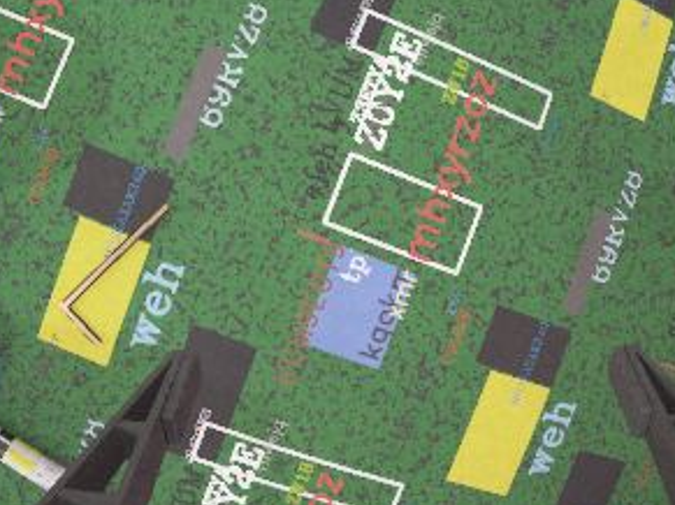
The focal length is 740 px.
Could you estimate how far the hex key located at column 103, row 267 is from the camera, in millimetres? About 365 mm.
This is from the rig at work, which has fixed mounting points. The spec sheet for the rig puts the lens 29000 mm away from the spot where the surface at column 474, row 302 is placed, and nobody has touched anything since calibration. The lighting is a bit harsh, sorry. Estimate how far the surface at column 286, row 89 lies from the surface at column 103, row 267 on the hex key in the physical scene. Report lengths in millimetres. approx 132 mm
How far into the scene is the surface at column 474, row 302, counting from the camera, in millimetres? I think there's been a mix-up: it looks like 400 mm, not 29000 mm.
